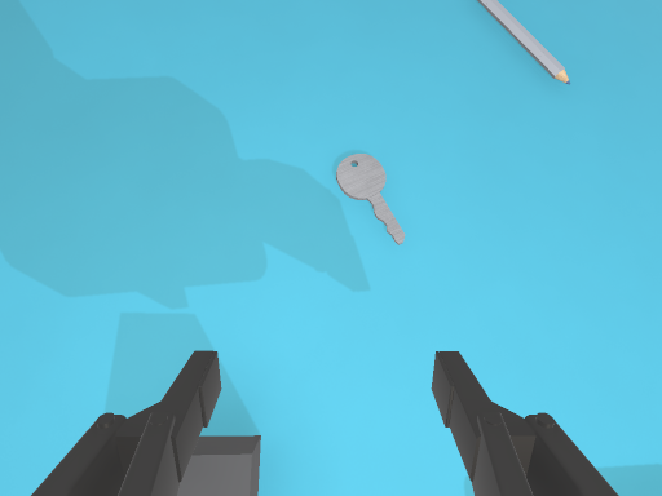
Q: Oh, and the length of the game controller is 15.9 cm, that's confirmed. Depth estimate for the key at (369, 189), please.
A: Approx. 21.3 cm.
